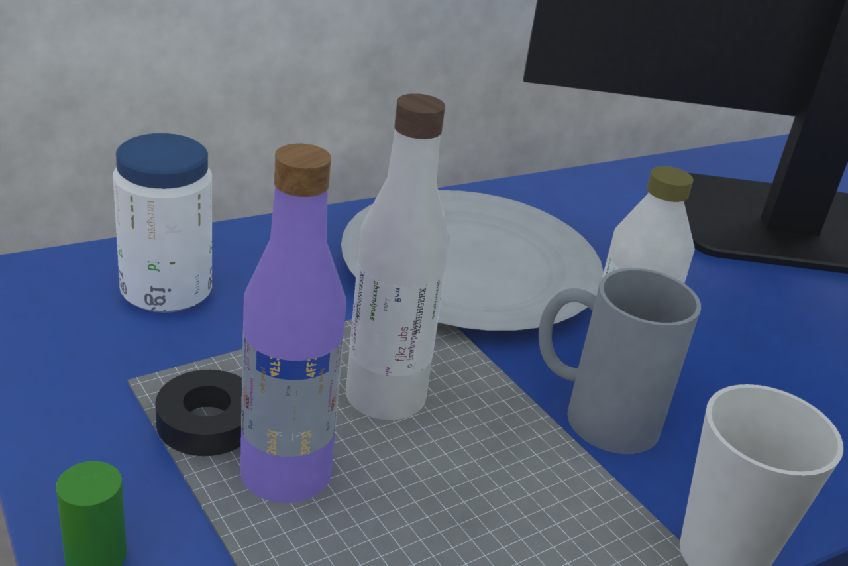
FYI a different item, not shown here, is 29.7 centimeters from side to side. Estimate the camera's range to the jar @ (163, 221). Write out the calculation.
Actual size ≈ 7.1 cm
Edges: (116, 223), (211, 223)
Size in pixels = 211 − 116 = 95 px
Focal length ≈ 1000 px
Depth = focal length × actual size ÷ size in pixels = 1000 × 7.1 ÷ 95 = 74.7 cm
